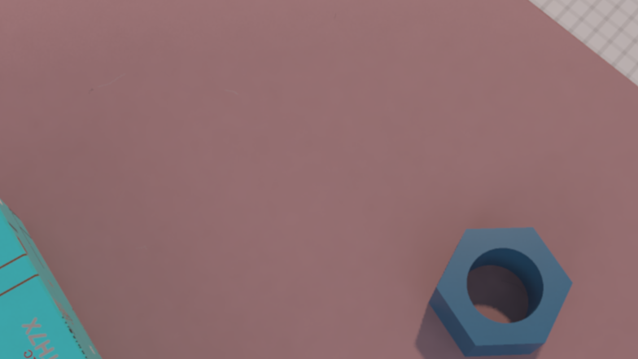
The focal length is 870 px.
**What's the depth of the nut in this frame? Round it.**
About 29 cm

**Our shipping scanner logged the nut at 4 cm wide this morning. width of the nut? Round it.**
4 cm

